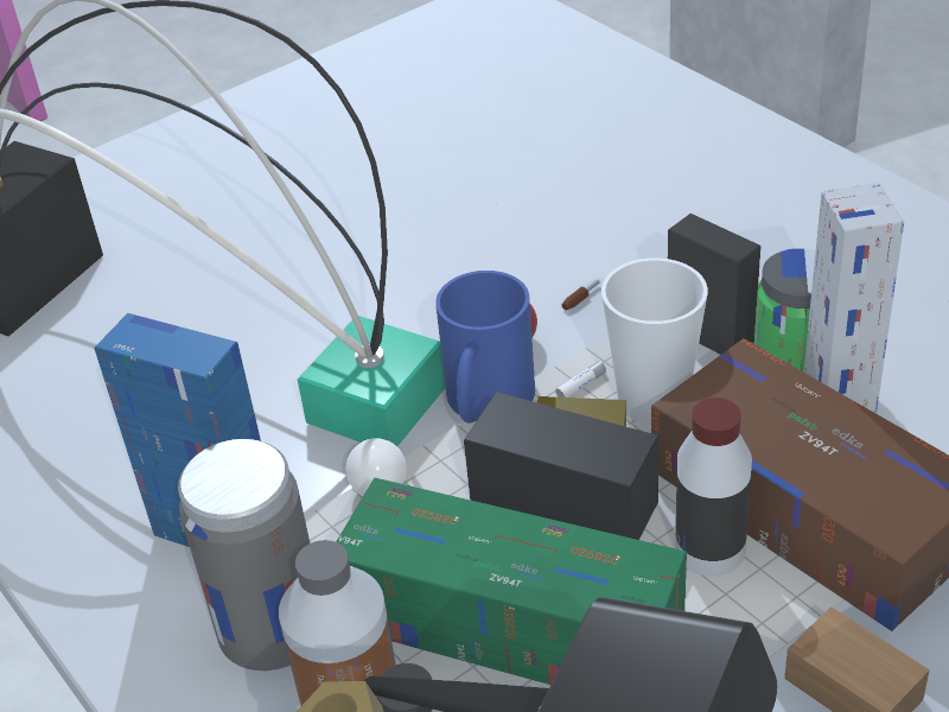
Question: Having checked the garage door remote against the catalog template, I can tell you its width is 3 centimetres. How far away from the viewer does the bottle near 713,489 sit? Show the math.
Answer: Physical span ≈ 4.5 cm
Opposite edges: (676, 485), (748, 488)
Span in pixels = √((748 − 676)² + (488 − 485)²) = 72 px
Focal length ≈ 1480 px
Distance = focal length × physical span / span in pixels = 1480 × 4.5 / 72 = 92.5 cm
